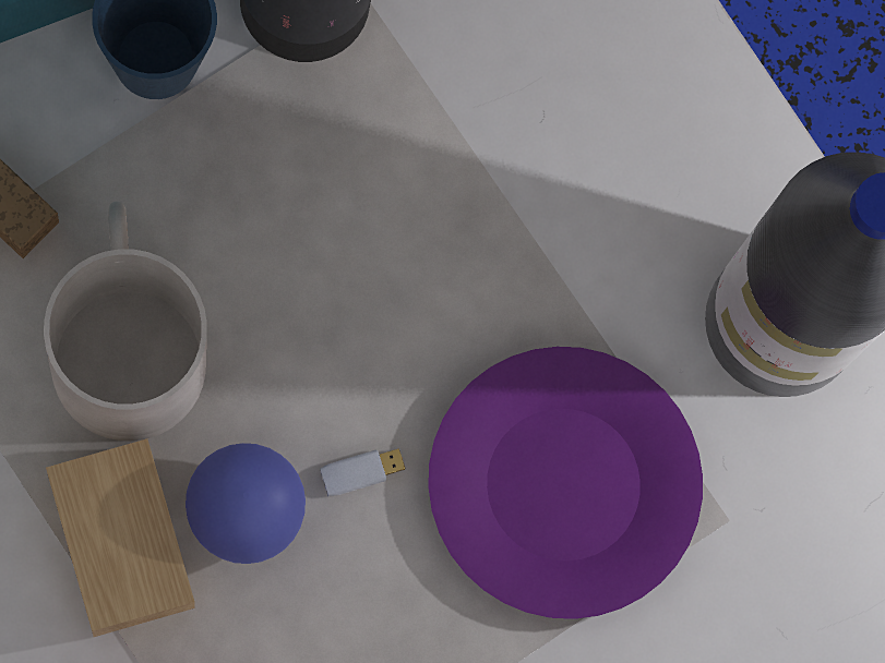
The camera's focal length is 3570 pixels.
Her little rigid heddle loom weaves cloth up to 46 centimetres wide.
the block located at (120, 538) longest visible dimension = 10 centimetres
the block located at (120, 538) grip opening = 6 centimetres
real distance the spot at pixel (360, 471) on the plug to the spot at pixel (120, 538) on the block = 14 centimetres
